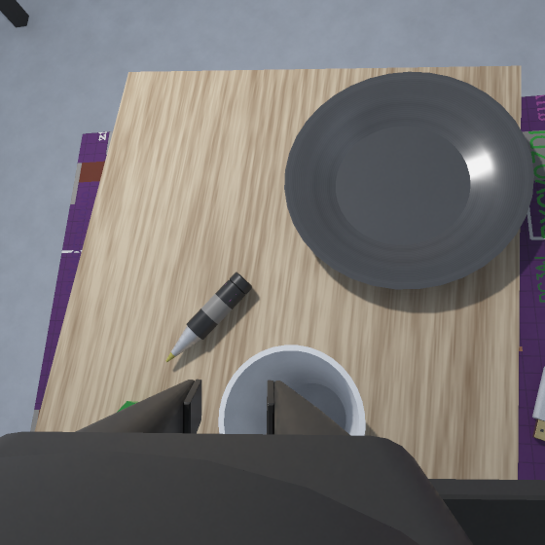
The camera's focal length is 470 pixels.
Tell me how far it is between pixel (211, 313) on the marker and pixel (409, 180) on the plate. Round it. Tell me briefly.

approx 0.19 metres

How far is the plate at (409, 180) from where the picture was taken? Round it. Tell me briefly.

0.37 metres, roughly.

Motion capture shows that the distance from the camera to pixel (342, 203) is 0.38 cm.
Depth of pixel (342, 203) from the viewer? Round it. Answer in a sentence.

About 0.38 metres, going by the photo. Is 0.38 cm a typo?

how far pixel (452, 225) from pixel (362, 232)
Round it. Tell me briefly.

roughly 0.07 metres

